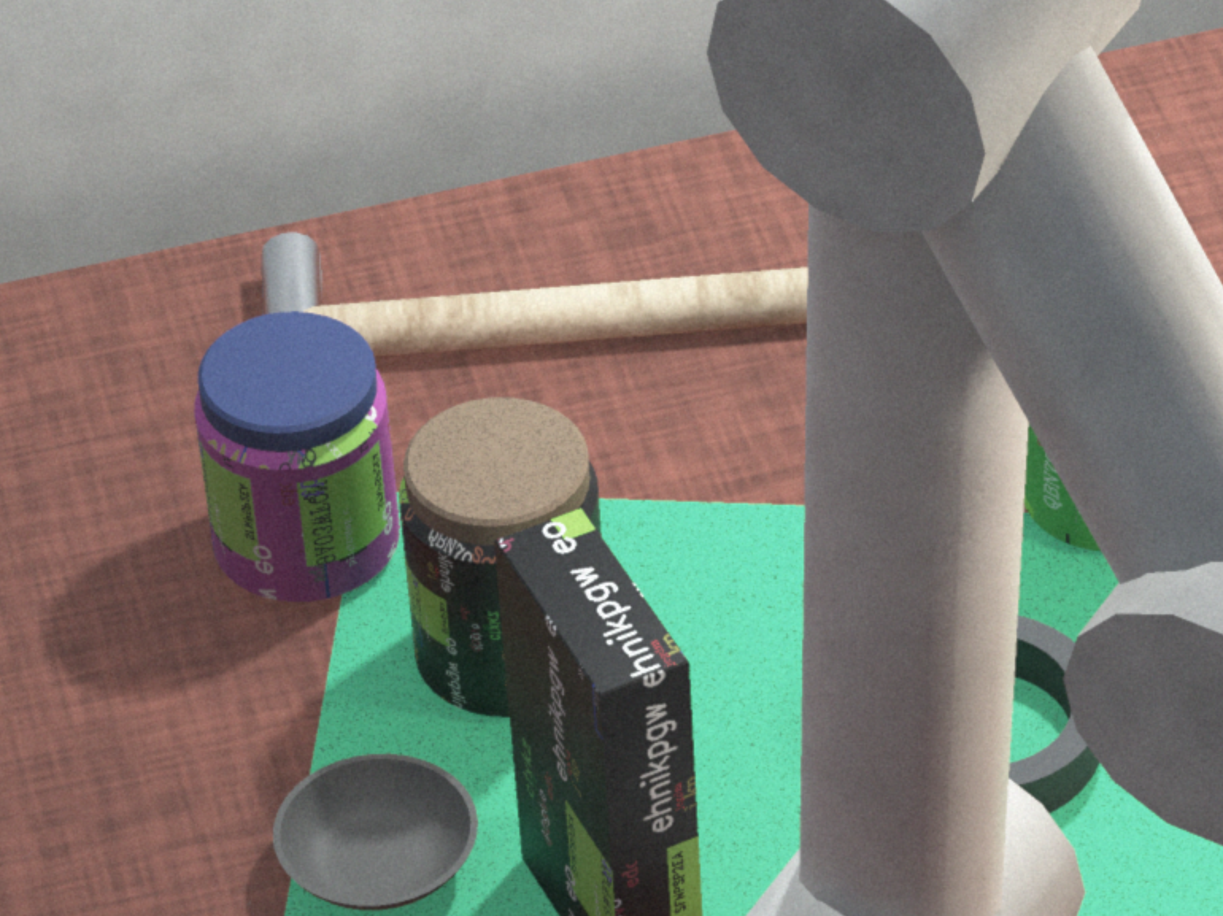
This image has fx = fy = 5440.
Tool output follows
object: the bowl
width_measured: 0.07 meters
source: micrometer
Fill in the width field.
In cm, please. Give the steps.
True span ≈ 7.0 cm (your figure)
There's nothing to calculate: the width is 7.0 cm.
